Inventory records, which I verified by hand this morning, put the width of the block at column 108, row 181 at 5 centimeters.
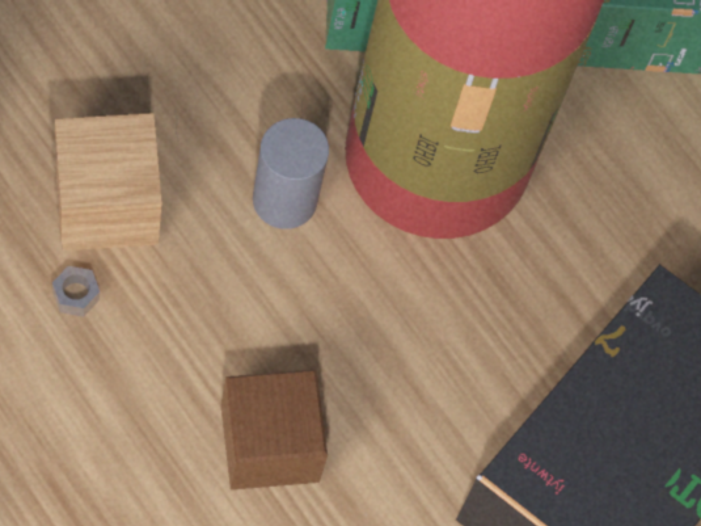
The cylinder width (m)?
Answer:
0.032 m
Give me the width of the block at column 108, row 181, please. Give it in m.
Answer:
0.05 m
